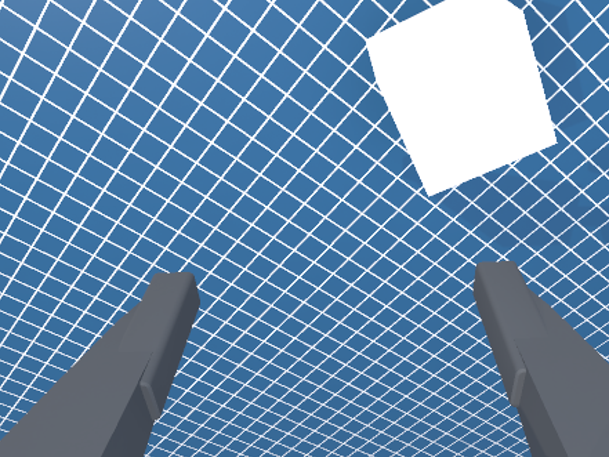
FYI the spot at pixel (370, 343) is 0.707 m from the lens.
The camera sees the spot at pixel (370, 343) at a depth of 0.707 m.
